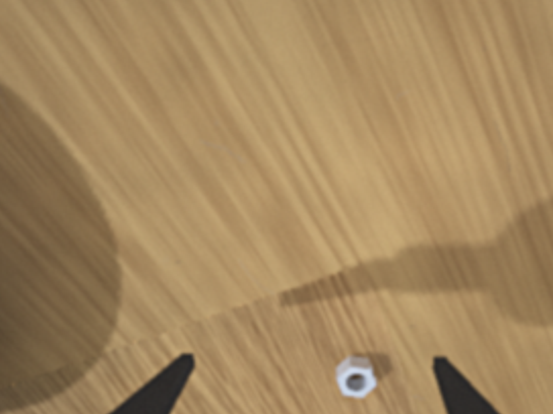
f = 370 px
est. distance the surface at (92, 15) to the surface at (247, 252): 10 cm
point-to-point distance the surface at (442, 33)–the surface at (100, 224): 15 cm
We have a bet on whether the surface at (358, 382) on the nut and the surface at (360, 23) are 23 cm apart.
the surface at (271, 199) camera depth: 15 cm
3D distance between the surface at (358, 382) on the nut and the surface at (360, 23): 15 cm
